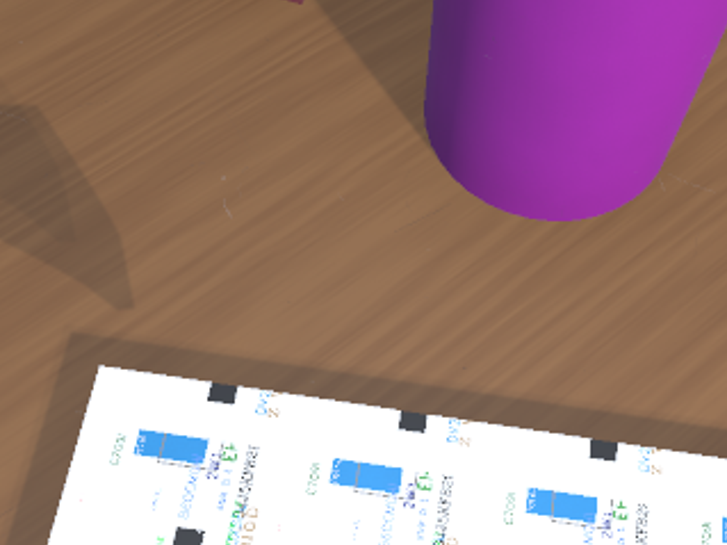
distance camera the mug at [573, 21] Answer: Somewhere near 10.3 inches.
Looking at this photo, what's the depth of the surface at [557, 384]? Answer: 12.3 inches, roughly.
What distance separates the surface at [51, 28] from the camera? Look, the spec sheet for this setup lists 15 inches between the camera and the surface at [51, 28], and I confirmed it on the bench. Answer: Based on your figure, 15 inches.
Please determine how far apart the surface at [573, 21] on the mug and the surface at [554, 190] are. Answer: I get 2.9 inches.
